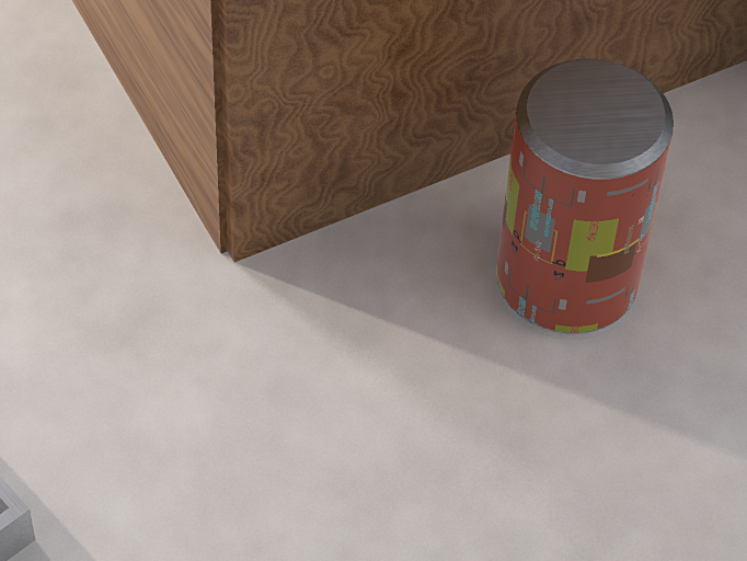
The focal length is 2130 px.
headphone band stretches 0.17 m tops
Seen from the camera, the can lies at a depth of 0.89 m.
